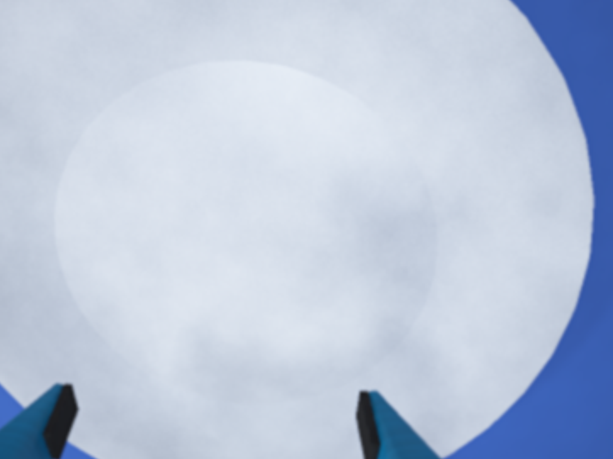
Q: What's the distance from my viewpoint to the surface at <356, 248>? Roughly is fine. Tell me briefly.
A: About 18cm from the camera.
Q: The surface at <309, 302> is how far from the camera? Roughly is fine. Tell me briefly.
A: The surface at <309, 302> sits about 19cm away.
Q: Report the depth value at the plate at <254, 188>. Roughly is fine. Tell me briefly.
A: 17cm.
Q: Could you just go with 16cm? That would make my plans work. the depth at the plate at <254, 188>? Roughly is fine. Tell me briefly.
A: About 17cm from the camera.
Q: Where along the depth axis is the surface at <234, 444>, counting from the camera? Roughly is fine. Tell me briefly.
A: Depth: 22cm.
